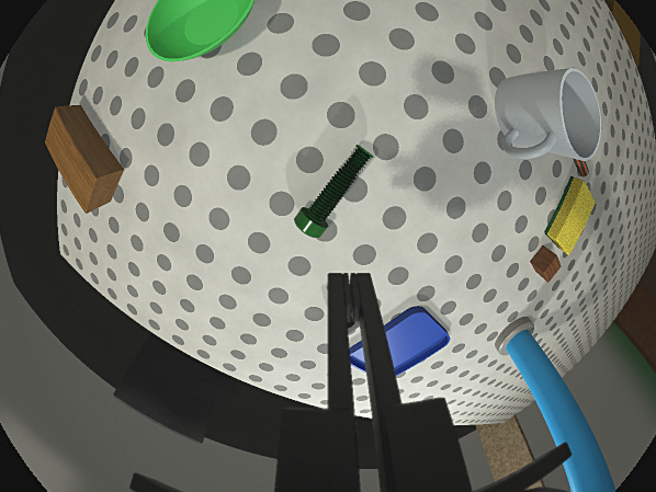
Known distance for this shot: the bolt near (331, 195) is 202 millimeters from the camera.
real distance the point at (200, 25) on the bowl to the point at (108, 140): 182 millimeters.
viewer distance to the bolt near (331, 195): 202 millimeters.
